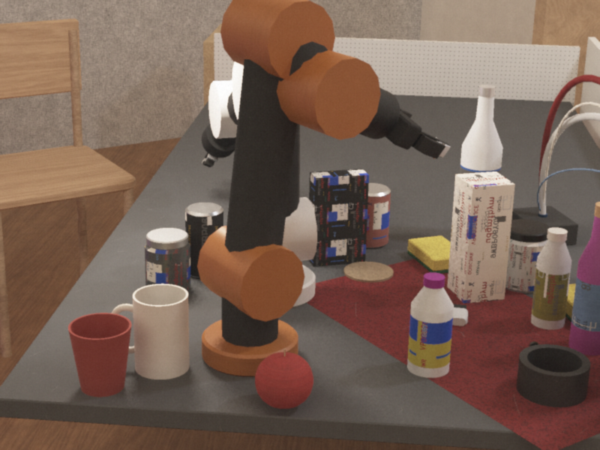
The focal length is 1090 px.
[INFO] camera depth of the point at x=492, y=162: 7ft
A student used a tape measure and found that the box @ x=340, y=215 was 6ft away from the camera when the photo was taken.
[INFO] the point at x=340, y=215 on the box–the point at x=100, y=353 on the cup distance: 2ft
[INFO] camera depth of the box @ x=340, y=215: 6ft
